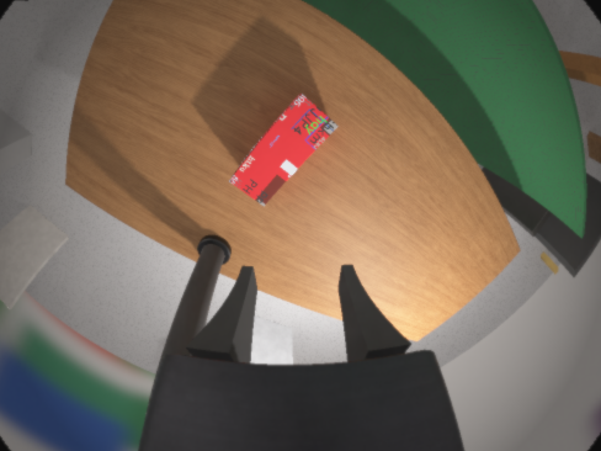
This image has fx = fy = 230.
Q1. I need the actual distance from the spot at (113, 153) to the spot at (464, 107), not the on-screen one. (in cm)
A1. I get 118 cm.

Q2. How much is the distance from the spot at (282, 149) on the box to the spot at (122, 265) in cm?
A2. It's about 185 cm.

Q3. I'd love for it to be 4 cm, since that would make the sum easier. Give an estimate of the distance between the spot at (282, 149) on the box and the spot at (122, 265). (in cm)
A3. I get 185 cm.

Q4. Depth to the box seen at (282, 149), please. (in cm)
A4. Maybe 35 cm.

